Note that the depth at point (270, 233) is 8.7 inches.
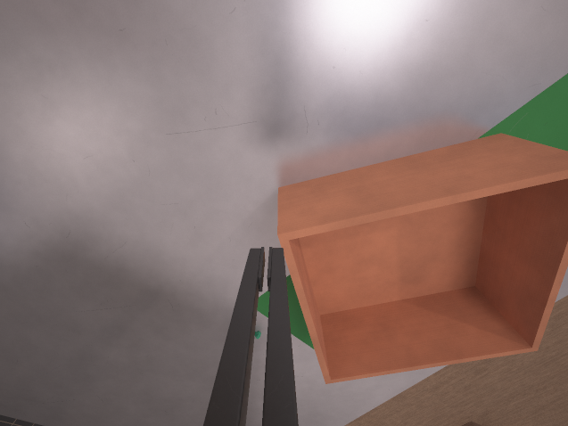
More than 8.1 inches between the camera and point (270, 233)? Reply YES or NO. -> YES.
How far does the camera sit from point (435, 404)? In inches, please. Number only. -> 61.9
